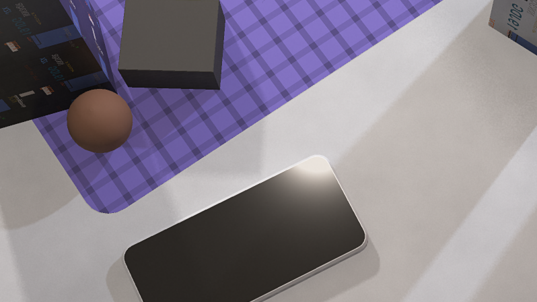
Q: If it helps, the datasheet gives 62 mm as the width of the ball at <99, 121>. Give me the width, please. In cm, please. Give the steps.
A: Physical span ≈ 6.2 cm (as stated)
There's nothing to calculate: the width is 6.2 cm.
